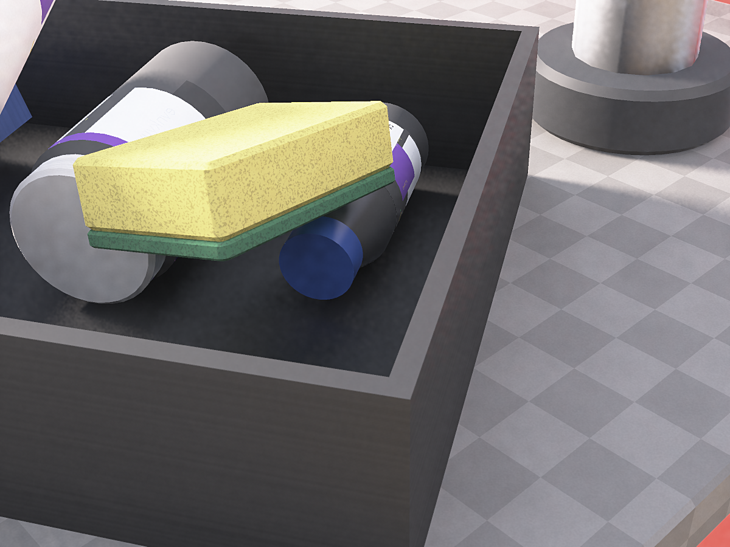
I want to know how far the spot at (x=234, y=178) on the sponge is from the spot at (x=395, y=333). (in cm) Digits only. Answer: 10.6
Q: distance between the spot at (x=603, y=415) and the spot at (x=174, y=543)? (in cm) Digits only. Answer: 15.1
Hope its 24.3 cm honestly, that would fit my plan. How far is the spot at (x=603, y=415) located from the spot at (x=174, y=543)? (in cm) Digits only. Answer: 15.1
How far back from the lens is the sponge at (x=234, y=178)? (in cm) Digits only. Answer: 30.5
